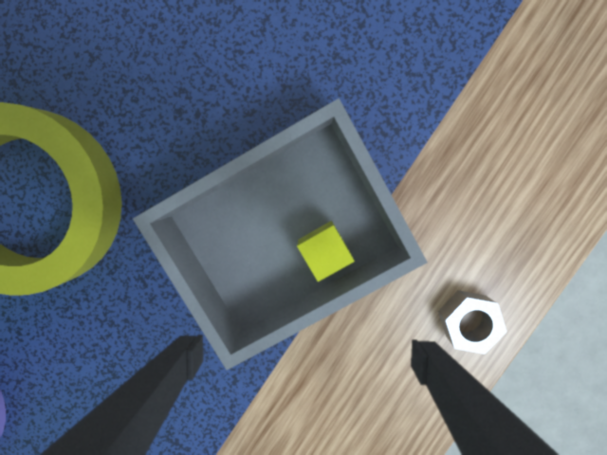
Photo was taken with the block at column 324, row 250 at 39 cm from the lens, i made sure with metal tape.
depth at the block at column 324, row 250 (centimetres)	39
